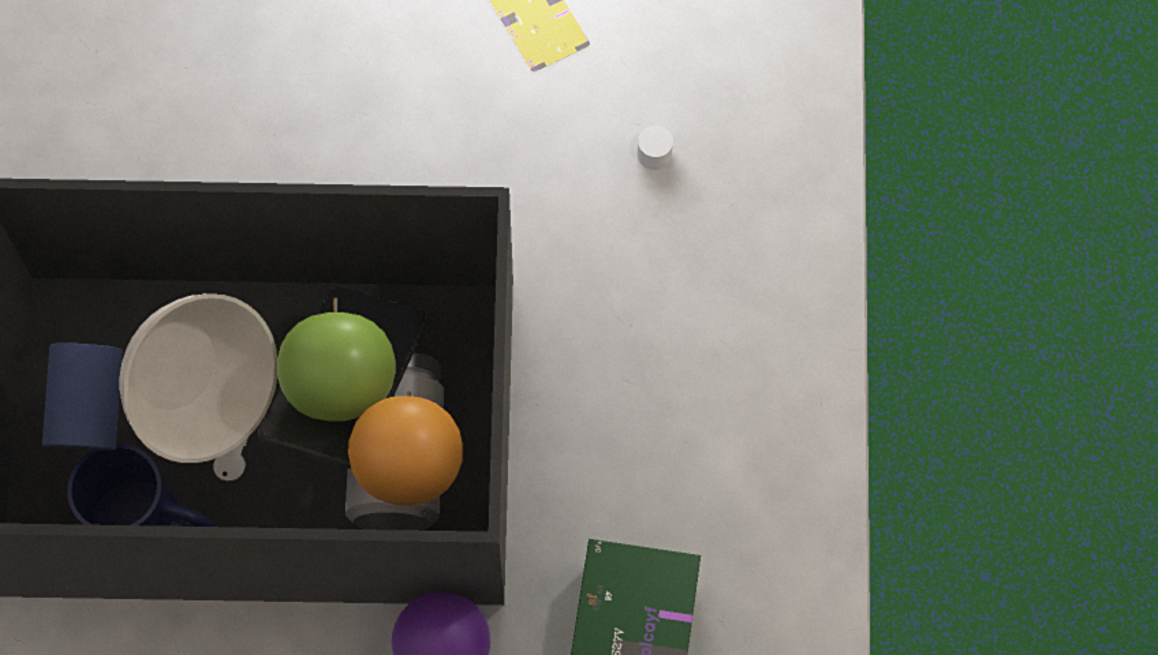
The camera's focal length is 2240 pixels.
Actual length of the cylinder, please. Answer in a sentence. The overall length of the cylinder works out to 0.07 meters.
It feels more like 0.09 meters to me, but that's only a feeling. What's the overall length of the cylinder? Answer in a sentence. The longest visible dimension of the cylinder is 0.07 meters.
